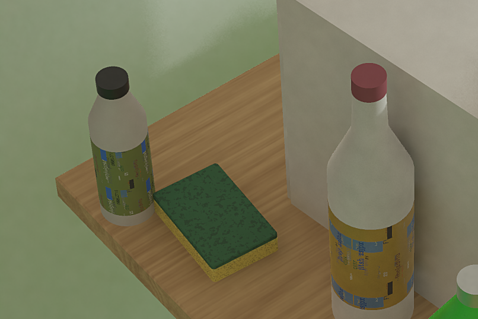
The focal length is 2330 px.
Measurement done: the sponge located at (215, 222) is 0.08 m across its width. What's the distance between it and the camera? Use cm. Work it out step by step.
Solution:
Actual span = 8.0 cm (from the question)
Edges: (184, 247), (245, 196)
Span in pixels = √((245 - 184)² + (247 - 196)²) = 80 px
Depth = focal length × actual span / span in pixels = 2330 × 8.0 / 80 = 233.0 cm
